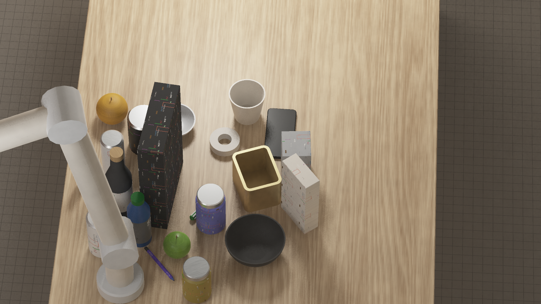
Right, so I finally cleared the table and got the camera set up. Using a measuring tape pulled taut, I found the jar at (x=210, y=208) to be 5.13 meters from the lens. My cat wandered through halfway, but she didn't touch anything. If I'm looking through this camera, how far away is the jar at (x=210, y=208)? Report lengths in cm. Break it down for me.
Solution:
Depth = 513.0 cm (as stated)
There's nothing to calculate: the depth is 513.0 cm.
